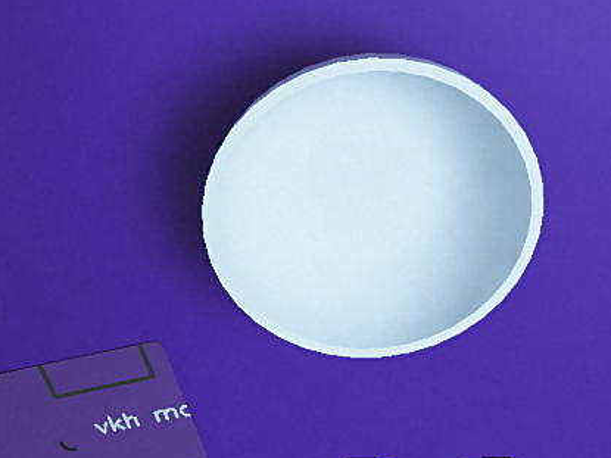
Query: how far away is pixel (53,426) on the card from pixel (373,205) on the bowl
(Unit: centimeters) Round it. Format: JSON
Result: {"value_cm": 13}
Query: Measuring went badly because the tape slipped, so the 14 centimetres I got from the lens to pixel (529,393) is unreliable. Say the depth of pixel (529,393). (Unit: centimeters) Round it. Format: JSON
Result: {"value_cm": 29}
